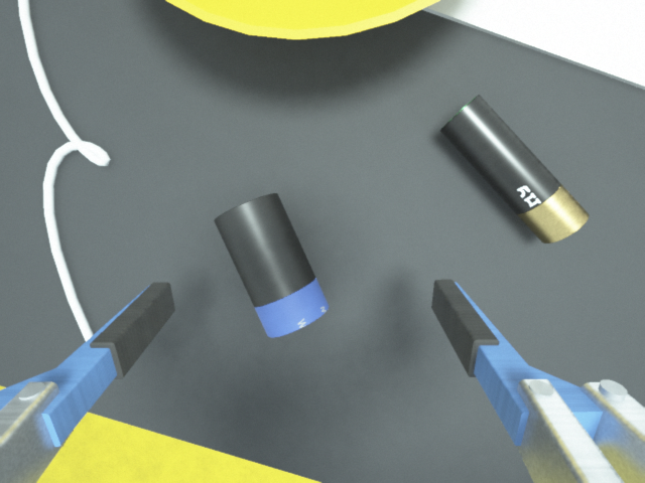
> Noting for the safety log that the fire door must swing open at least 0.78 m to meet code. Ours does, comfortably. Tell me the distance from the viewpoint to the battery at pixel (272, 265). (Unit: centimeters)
15
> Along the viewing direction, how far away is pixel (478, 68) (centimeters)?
15.9
